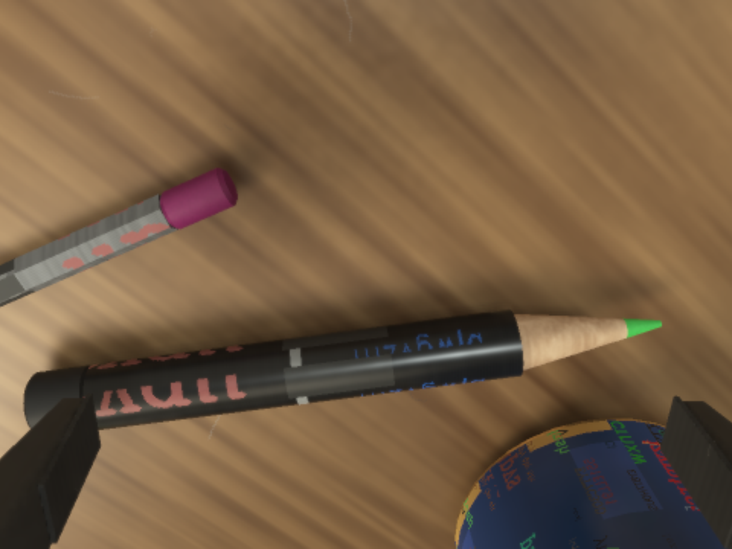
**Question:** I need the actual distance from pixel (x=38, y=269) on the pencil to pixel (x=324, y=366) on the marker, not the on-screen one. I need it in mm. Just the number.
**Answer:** 66

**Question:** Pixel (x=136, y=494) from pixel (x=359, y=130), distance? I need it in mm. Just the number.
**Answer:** 115

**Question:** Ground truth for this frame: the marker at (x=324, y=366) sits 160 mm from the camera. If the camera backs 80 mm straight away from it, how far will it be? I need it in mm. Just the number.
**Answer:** 240

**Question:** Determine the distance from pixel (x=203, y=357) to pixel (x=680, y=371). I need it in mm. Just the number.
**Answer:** 121

